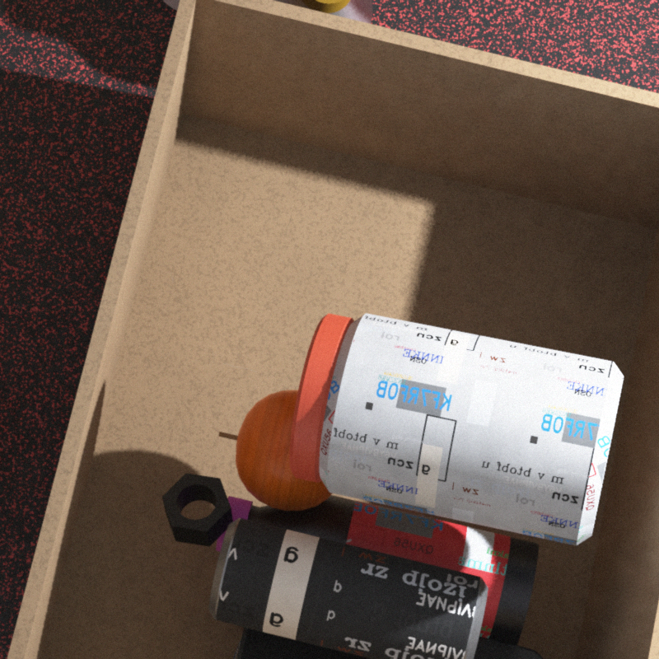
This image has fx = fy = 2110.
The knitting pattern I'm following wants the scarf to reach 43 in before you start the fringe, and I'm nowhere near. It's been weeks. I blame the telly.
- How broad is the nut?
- Around 1.3 in
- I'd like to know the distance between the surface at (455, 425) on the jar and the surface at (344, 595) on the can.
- Around 4.6 in
